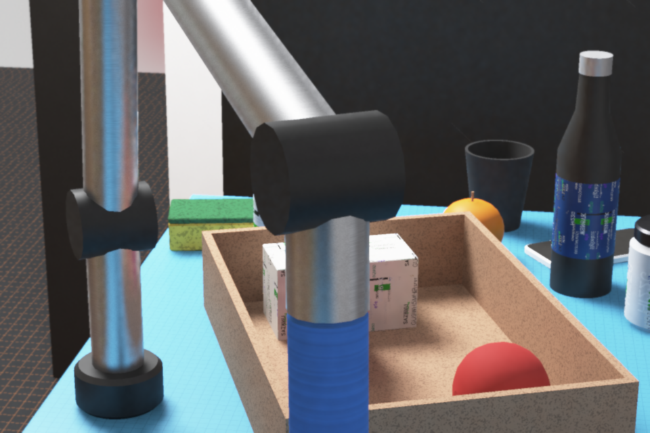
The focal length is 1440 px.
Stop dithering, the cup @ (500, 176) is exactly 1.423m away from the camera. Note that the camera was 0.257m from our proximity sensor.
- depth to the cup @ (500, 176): 1.423m
